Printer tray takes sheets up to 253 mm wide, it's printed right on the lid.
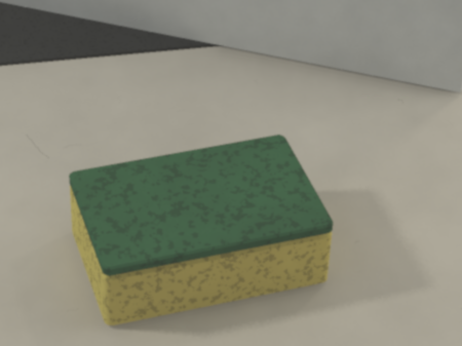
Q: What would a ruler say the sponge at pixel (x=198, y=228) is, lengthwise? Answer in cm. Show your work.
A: Distance ≈ 69.4 cm
Opposite edges: (79, 251), (321, 202)
Size in pixels = √((321 − 79)² + (251 − 202)²) = 247 px
Focal length ≈ 1420 px
Actual size = distance × size in pixels / focal length = 69.4 × 247 / 1420 = 12.1 cm
